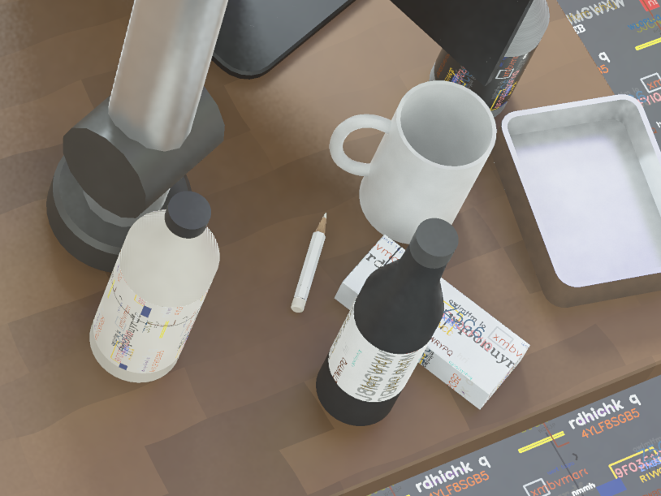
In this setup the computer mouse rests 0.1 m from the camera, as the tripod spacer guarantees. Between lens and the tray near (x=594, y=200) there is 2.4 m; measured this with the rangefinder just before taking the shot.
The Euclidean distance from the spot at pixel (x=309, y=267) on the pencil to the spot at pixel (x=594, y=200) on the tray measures 0.2 m.
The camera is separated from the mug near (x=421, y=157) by 2.3 m.
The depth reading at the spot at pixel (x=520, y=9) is 2.2 m.
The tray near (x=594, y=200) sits 2.4 m from the camera.
